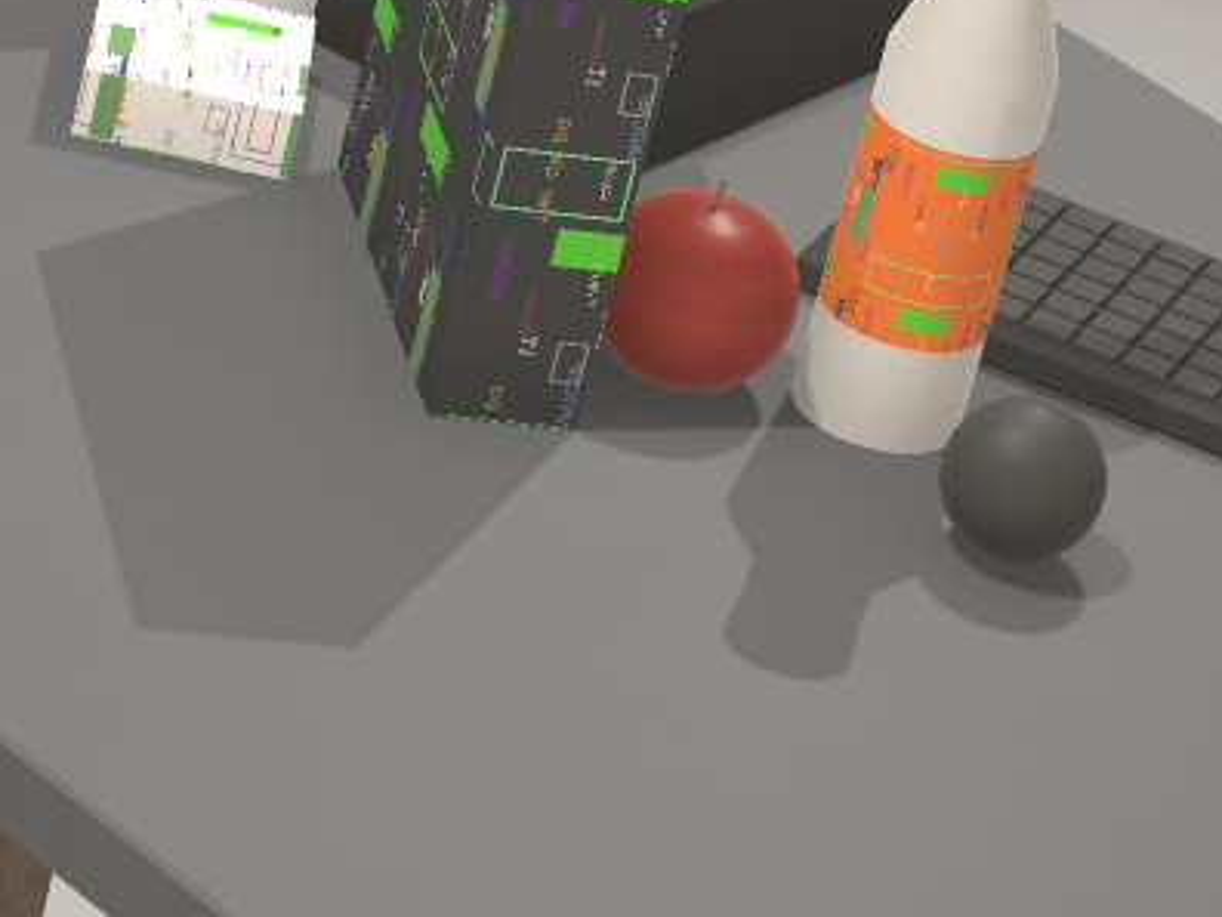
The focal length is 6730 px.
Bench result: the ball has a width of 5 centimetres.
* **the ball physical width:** 5 centimetres
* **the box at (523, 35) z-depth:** 198 centimetres
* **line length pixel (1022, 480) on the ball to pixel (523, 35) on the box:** 20 centimetres
